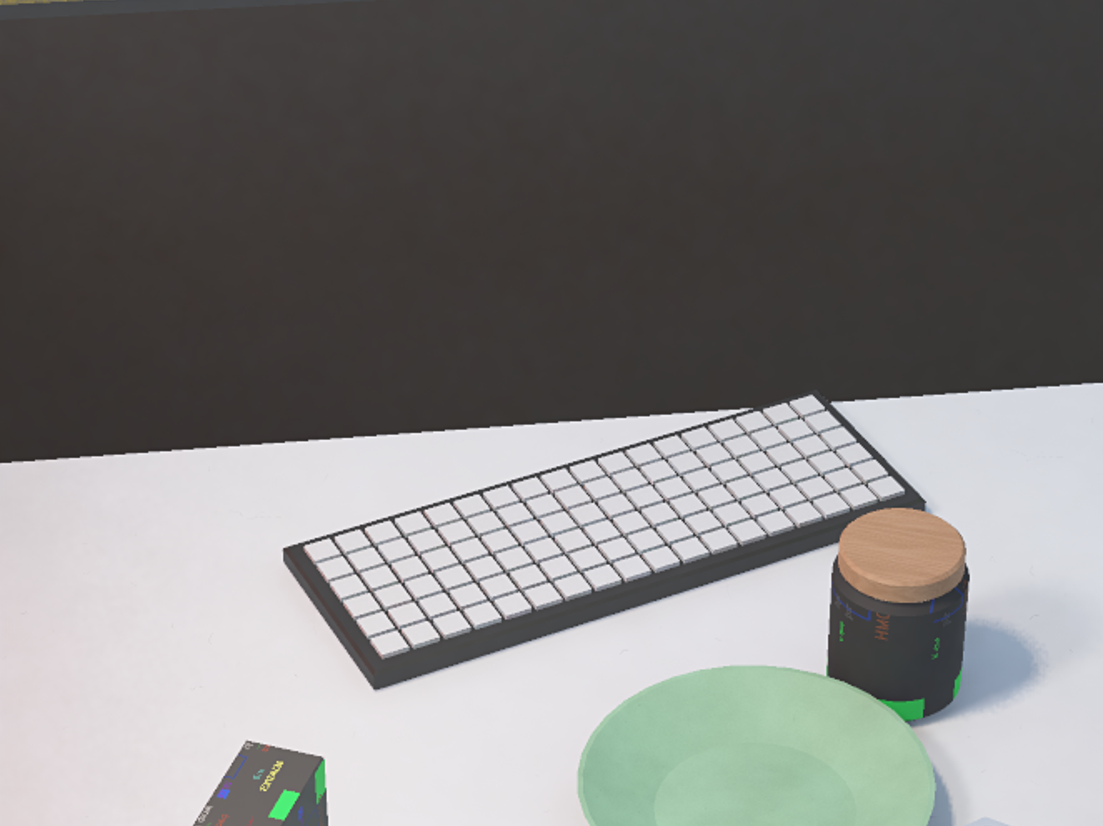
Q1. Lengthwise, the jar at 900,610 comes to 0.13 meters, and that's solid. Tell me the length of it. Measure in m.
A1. 0.13 meters

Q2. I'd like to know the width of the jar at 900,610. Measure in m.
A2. 0.09 meters

